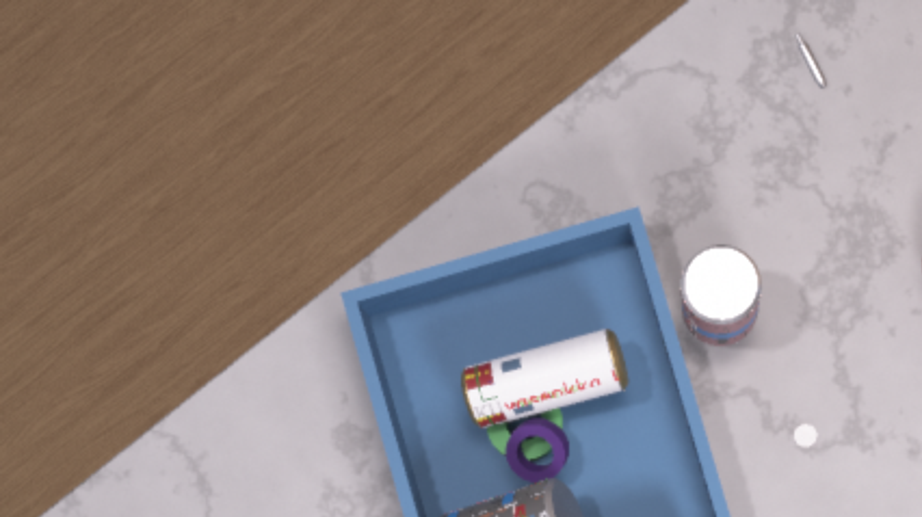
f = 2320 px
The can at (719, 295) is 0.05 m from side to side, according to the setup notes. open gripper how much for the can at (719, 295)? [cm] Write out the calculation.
Actual span ≈ 5.0 cm (given)
No estimate is needed, so the answer is 5.0 cm.
